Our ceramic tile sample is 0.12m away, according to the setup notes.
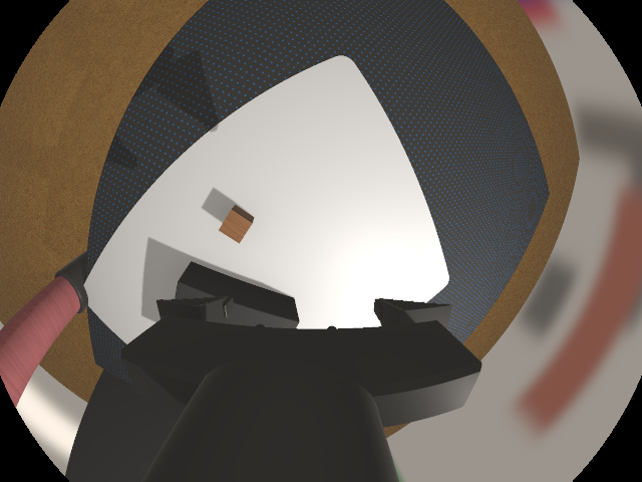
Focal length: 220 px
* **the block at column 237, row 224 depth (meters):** 0.22
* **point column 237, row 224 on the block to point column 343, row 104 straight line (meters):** 0.19
